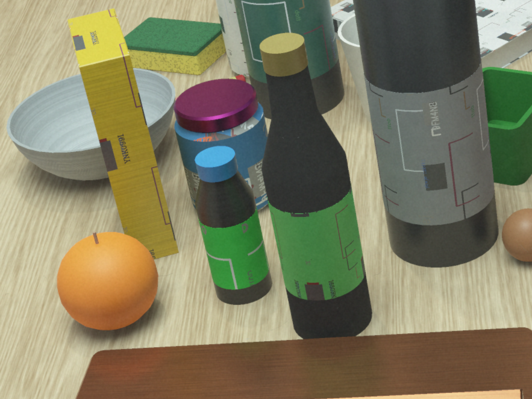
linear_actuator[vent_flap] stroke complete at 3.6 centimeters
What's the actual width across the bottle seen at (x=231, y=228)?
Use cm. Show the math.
Depth ≈ 102.1 cm
Edges: (201, 231), (258, 219)
Size in the image = sqrt((258 - 201)^2 + (231 - 219)^2) = 58 px
Focal length ≈ 1360 px
Actual size = depth * size in the image / focal length = 102.1 * 58 / 1360 = 4.4 cm
